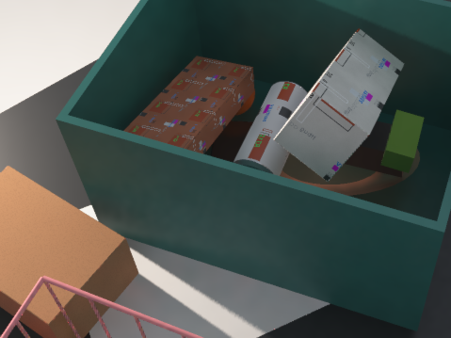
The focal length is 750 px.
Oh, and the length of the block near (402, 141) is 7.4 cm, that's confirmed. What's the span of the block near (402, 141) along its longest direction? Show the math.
True span ~ 7.4 cm, as given
So the length is 7.4 cm.
